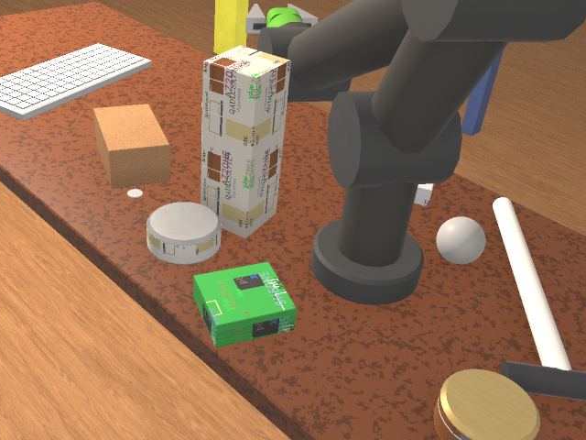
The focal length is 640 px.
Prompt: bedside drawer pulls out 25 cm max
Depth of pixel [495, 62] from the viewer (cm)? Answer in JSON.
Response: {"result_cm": 244.1}

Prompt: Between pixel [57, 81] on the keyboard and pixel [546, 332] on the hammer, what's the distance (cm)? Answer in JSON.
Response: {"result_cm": 84}

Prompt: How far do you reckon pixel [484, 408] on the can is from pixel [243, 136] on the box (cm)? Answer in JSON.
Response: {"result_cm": 36.8}

